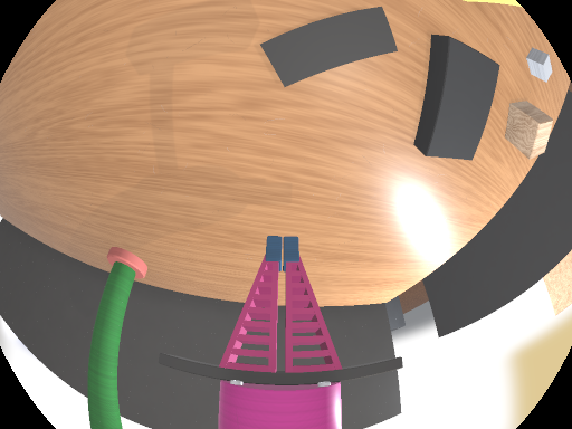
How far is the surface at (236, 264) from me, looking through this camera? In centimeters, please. roughly 28.4 centimetres
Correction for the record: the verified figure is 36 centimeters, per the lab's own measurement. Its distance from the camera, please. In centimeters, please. 36 centimetres
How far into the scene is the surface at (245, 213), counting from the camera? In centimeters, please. roughly 25.8 centimetres
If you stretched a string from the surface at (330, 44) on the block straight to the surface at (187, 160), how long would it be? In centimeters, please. roughly 18 centimetres
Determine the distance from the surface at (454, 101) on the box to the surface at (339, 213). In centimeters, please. roughly 20.1 centimetres
